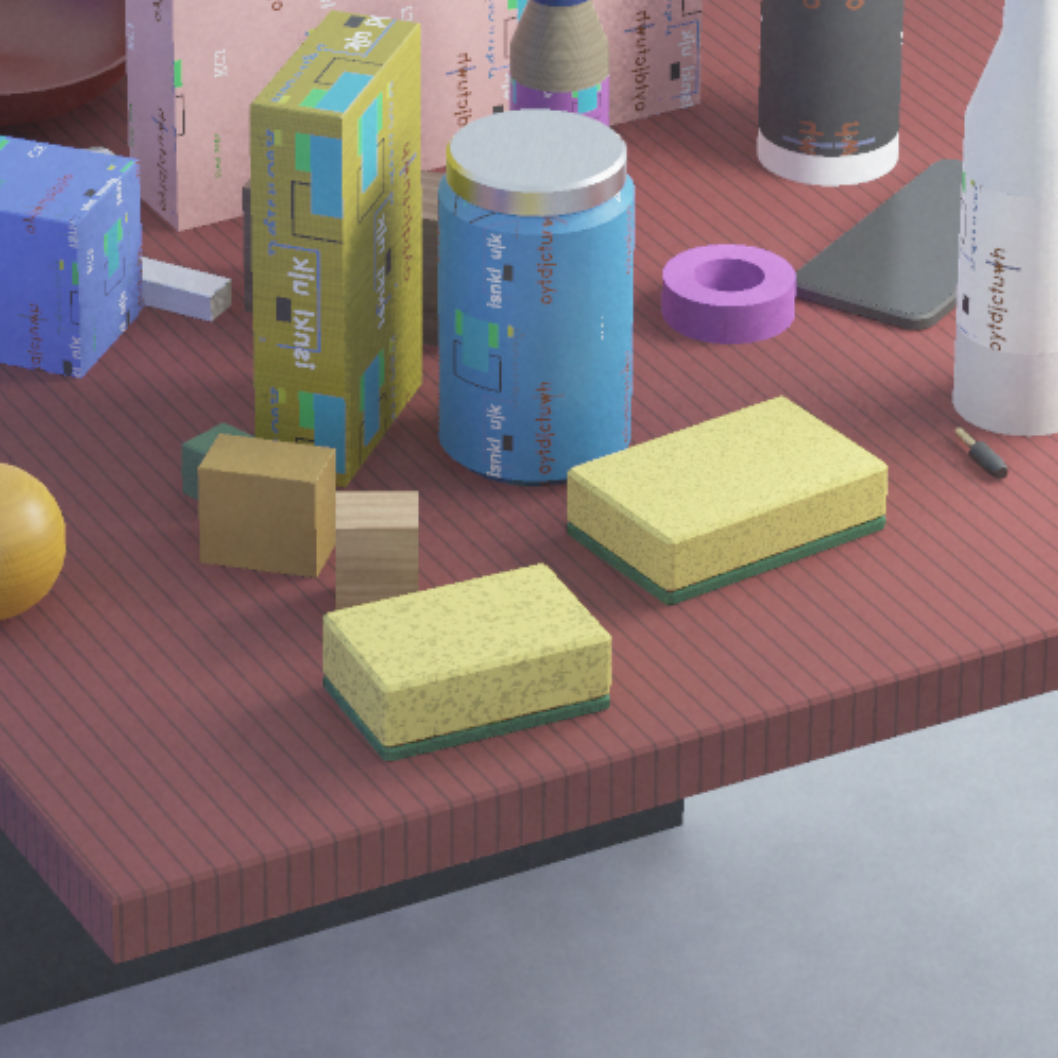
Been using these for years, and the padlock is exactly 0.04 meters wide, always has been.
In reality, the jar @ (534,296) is 0.08 meters wide.
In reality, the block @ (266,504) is 0.06 meters wide.
